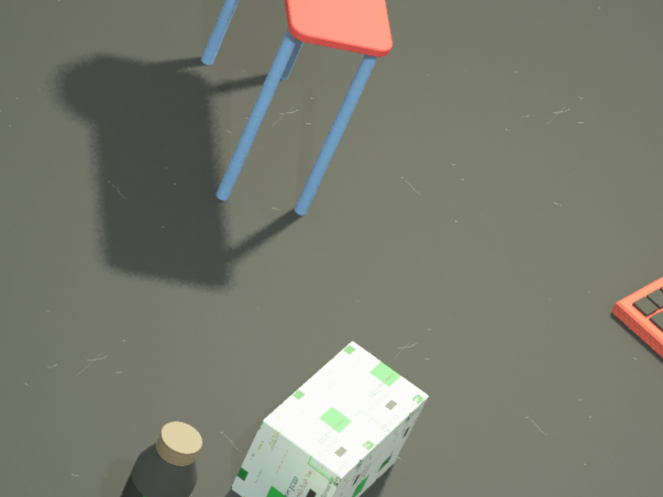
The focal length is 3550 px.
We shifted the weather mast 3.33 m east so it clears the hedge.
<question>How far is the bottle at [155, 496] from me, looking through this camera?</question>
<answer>I'd estimate 2.49 m.</answer>
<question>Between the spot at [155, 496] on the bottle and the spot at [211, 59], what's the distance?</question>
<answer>Straight line: 0.59 m.</answer>
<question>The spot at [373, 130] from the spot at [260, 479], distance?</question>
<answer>About 0.48 m apart.</answer>
